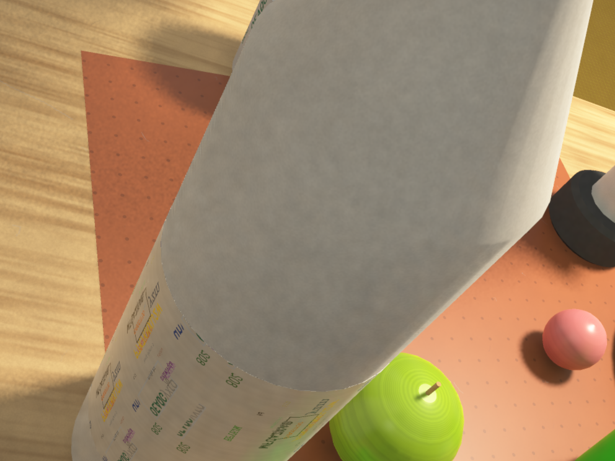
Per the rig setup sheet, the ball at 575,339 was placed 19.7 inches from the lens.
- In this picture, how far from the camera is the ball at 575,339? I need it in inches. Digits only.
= 19.7
